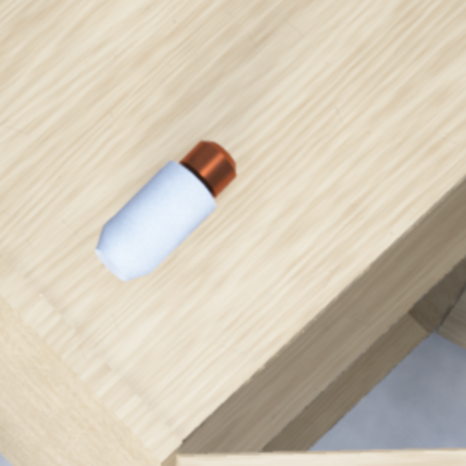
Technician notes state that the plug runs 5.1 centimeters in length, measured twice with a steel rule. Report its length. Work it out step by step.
True size = 5.1 cm (your figure)
No estimate is needed, so the answer is 5.1 cm.
